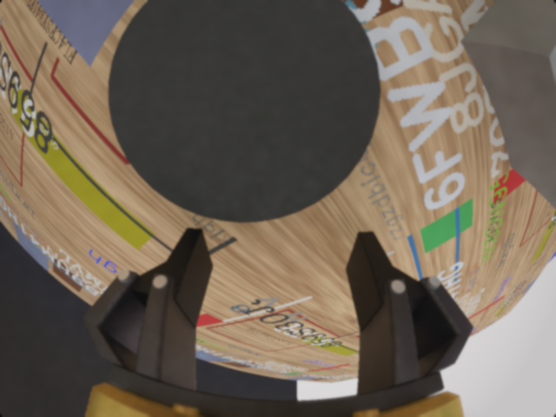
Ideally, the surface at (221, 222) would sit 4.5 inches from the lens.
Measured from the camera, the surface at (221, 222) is 3.8 inches away.
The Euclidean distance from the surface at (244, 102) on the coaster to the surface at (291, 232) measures 2.4 inches.
